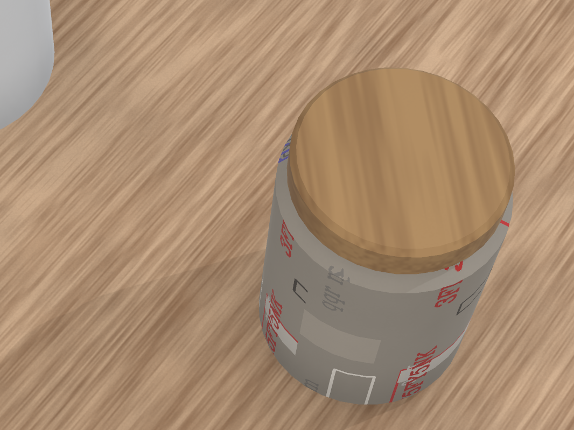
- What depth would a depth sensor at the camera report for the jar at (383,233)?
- around 17.9 in
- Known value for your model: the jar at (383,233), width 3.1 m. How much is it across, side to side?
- About 3.1 in, going by the photo. Is 3.1 m a typo?
